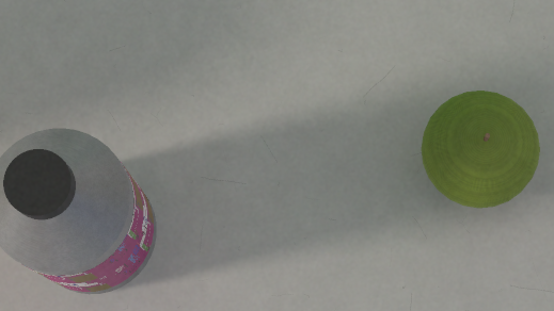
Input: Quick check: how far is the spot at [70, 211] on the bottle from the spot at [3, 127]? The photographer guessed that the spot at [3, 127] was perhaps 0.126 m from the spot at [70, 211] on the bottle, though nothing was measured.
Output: 0.175 m
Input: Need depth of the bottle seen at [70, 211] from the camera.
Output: 0.71 m
